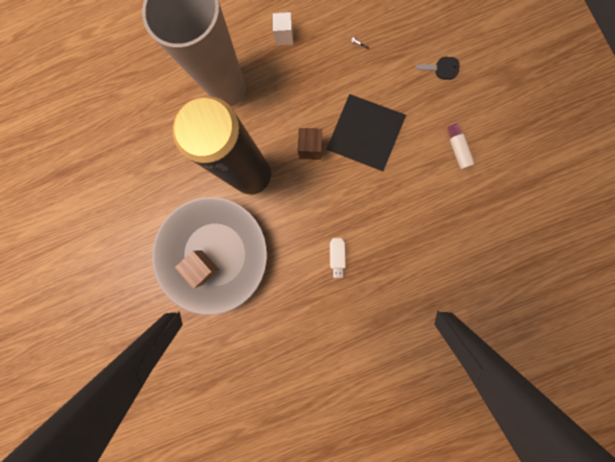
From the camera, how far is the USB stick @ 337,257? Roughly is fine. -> 30cm
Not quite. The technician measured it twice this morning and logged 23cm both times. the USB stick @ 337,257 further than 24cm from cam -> No
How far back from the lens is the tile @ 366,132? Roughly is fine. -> 24cm
